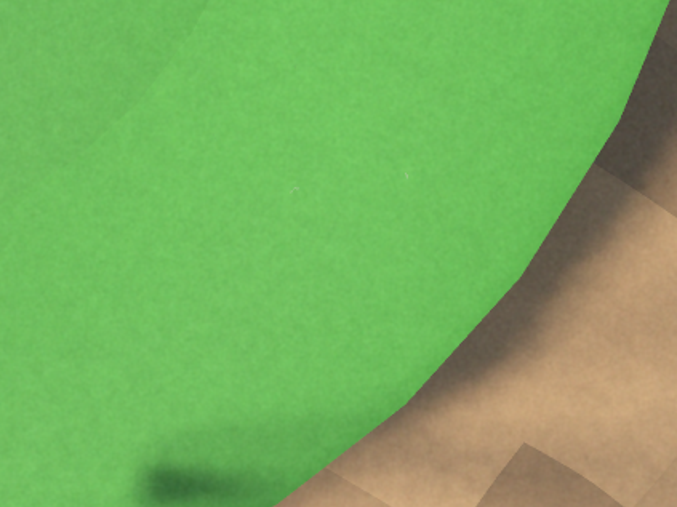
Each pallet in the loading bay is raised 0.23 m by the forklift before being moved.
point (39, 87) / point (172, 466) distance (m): 0.06
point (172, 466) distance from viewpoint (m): 0.126
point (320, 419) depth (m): 0.121
